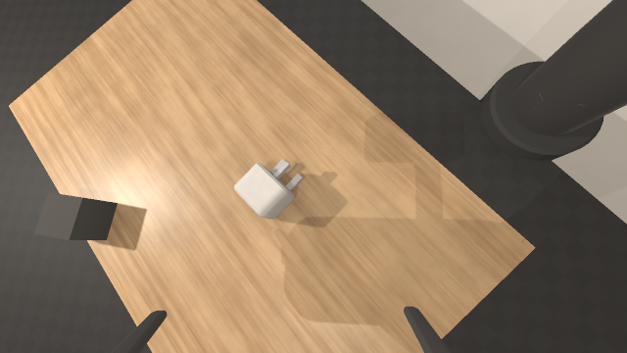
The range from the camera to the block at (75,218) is 264 millimeters.
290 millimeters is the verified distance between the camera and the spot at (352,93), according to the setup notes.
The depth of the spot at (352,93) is 290 millimeters.
